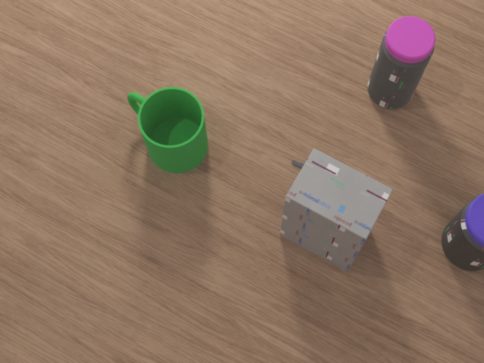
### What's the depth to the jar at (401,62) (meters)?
~0.913 m

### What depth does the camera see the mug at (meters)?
~1.027 m

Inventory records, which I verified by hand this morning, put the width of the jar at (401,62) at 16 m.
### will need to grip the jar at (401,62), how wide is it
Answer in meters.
It looks closer to 0.063 m, so I'd double-check that 16 m.

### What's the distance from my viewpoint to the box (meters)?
~0.816 m

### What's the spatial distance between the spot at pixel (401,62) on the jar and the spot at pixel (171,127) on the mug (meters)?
~0.326 m

